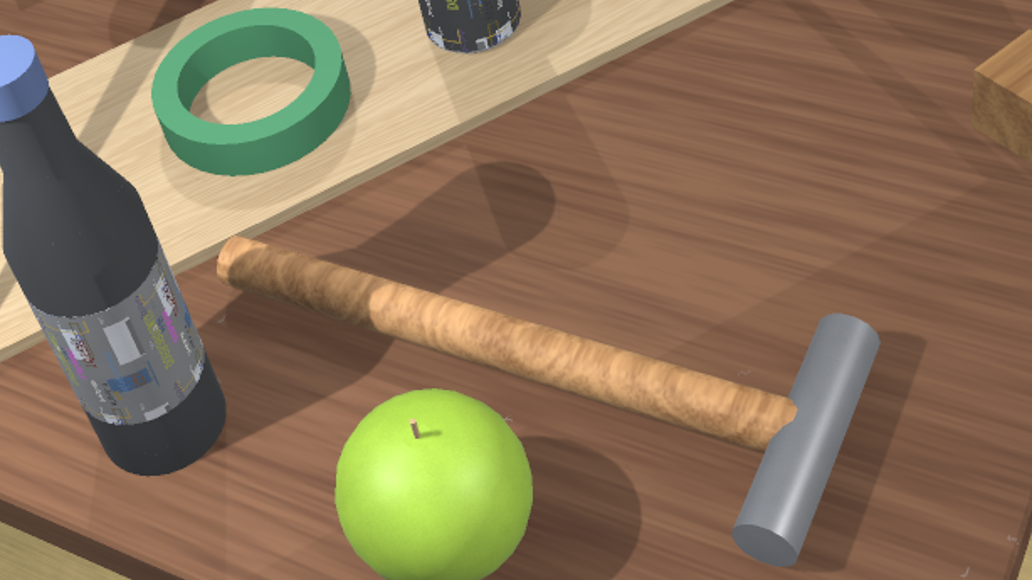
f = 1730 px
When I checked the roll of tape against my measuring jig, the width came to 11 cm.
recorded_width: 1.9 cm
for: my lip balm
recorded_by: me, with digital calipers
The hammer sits 79.6 cm from the camera.
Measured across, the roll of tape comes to 11 cm.
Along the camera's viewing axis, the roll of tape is 94.9 cm out.
